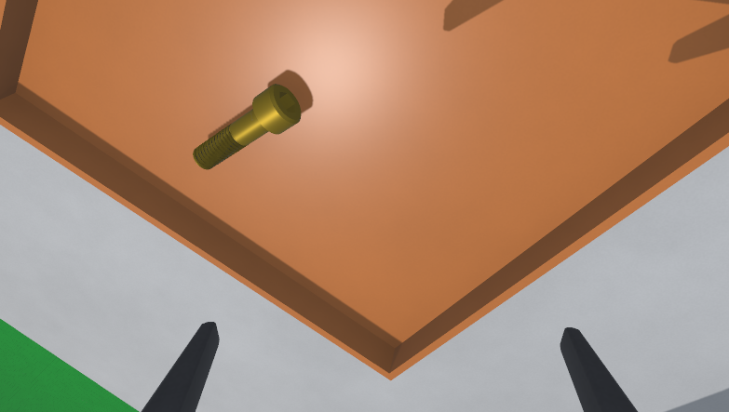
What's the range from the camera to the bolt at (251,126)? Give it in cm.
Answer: approximately 17.8 centimeters
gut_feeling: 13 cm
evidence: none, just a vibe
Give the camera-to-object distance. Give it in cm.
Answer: approximately 17.8 centimeters
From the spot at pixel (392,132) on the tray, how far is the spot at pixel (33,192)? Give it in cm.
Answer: approximately 18.3 centimeters
